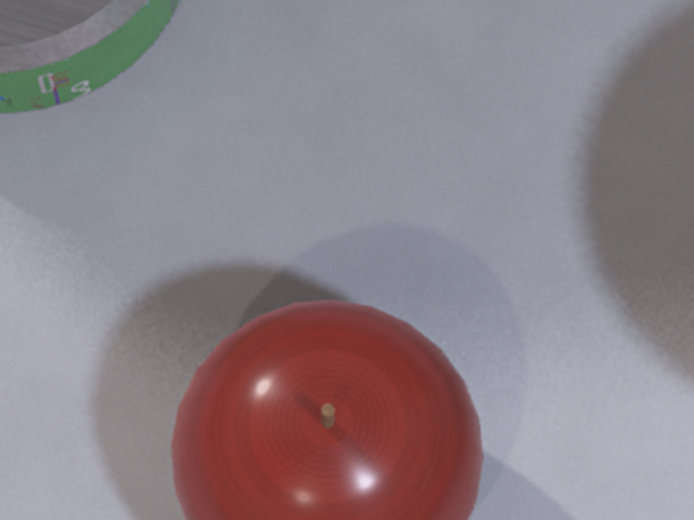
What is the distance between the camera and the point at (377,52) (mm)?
655 mm
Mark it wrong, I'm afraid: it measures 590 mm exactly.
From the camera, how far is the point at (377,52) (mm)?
590 mm
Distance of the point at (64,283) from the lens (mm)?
575 mm
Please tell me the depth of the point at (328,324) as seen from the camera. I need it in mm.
524 mm
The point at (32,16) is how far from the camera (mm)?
558 mm
